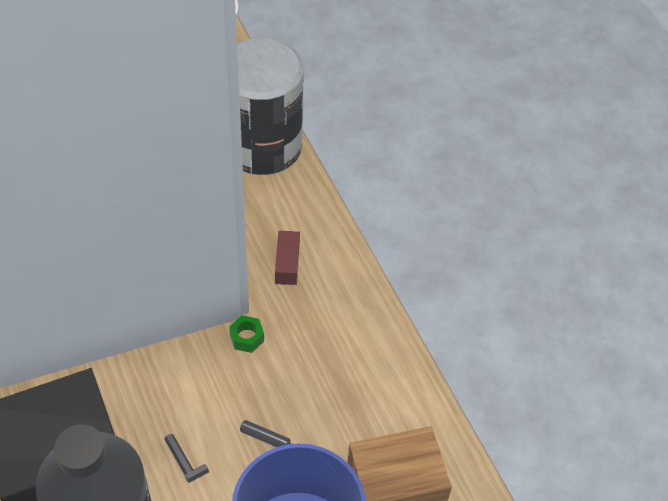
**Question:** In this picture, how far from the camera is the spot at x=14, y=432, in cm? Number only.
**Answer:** 81

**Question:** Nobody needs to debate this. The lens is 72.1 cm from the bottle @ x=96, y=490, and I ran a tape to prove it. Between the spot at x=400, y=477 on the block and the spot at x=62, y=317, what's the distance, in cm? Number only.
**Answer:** 28.8

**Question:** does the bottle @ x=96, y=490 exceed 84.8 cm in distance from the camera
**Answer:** no

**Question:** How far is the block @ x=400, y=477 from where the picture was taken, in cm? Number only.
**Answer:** 82.9

